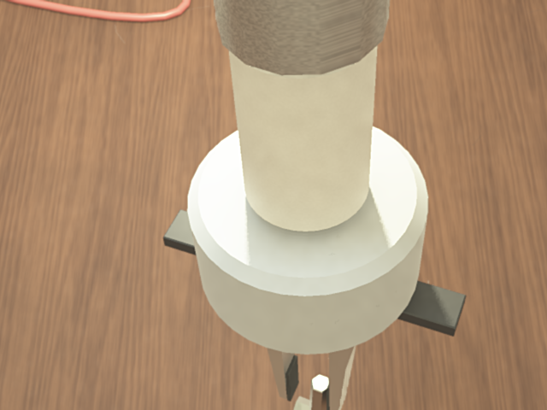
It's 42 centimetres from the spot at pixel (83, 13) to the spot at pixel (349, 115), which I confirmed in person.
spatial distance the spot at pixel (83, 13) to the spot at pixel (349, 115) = 42 centimetres
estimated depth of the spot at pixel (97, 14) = 57 centimetres
